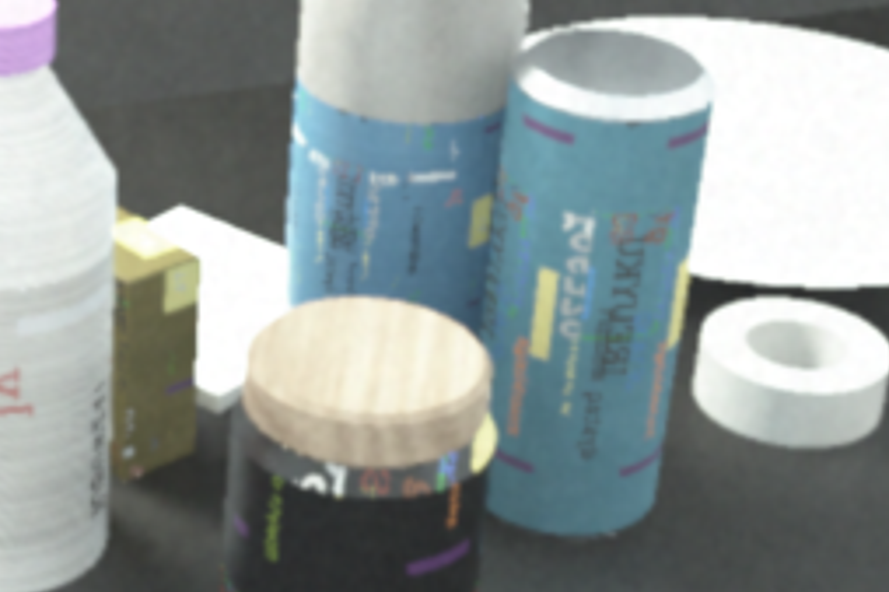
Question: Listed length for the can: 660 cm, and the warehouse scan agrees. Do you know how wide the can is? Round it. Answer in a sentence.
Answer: My estimate is 5 cm.

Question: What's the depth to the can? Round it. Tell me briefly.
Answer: 68 cm.

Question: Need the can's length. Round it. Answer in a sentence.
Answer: Roughly 14 cm. The 660 cm figure must have the wrong number or unit.

